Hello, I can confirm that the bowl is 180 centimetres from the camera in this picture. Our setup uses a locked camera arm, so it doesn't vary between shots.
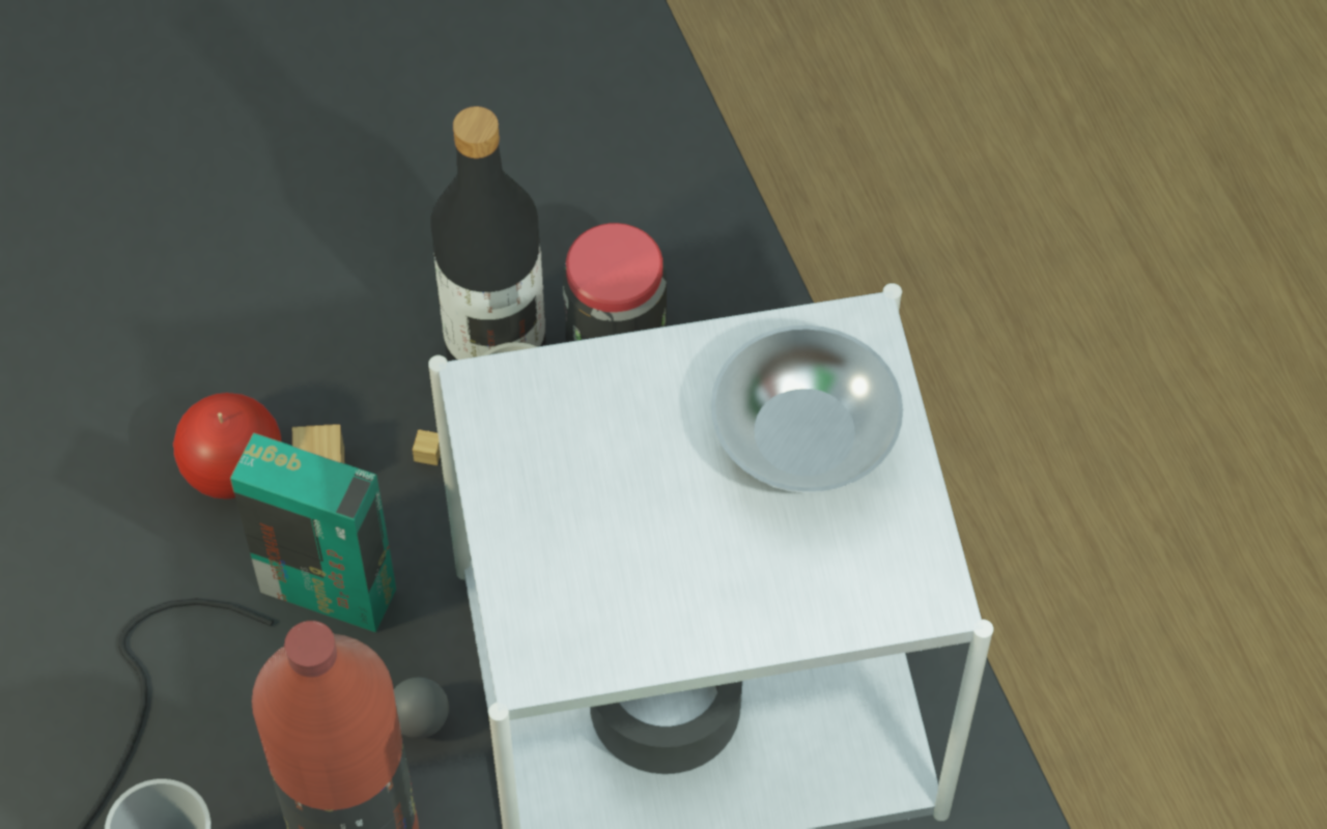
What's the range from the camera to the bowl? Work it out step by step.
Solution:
Depth = 180.0 cm, as given
Answer: 180.0 cm
